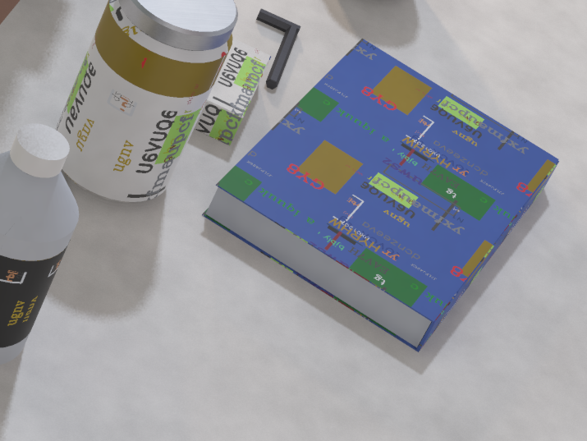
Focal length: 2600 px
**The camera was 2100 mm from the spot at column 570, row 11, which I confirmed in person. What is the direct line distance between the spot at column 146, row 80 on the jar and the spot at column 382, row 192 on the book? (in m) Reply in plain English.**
0.22 m

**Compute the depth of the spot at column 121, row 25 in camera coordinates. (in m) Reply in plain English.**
Depth: 1.62 m.

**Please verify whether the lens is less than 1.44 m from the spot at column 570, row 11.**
no

